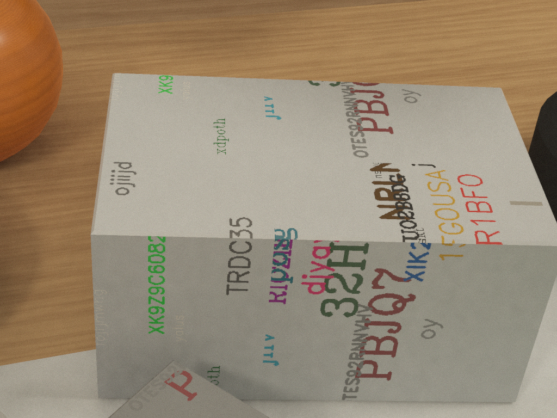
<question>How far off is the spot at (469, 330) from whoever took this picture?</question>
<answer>29.9 centimetres</answer>
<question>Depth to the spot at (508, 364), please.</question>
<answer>30.8 centimetres</answer>
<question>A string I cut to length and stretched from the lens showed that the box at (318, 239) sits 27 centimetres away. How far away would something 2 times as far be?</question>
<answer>54 centimetres</answer>
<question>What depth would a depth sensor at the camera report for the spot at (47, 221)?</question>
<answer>36.7 centimetres</answer>
